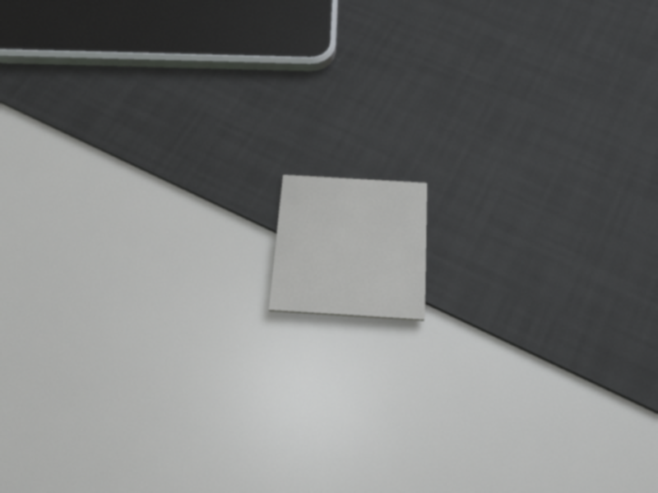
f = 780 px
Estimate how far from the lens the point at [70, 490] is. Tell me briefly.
Roughly 26.3 cm from the viewpoint.

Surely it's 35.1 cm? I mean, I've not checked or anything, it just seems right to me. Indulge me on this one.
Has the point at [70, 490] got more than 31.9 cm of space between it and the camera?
No.

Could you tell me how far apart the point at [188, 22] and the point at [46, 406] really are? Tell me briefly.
It comes to 16.7 cm.

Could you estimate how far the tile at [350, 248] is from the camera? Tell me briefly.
I'd say 29.5 cm.

